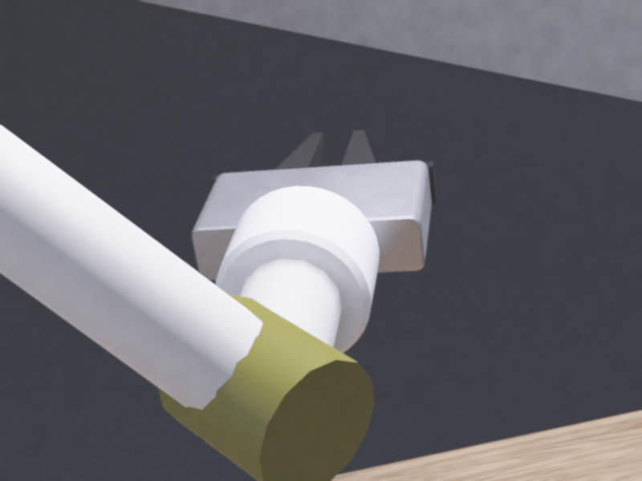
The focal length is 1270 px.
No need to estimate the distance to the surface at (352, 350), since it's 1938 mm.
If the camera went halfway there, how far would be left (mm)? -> 969 mm
